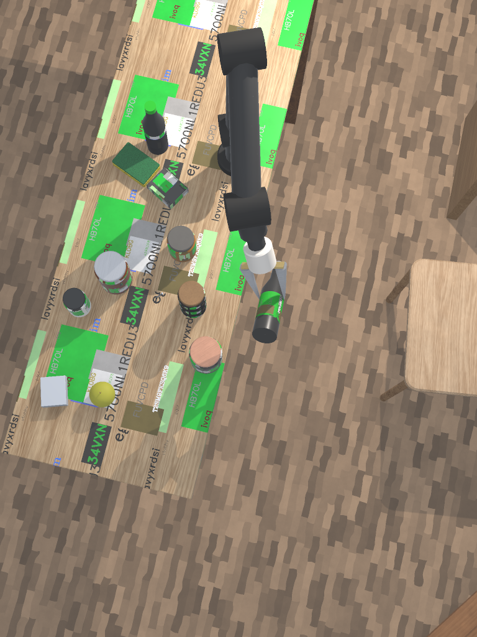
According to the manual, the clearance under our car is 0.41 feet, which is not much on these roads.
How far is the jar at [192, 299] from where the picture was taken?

6.6 feet

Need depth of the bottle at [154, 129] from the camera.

6.8 feet

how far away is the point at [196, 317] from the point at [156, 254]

0.7 feet

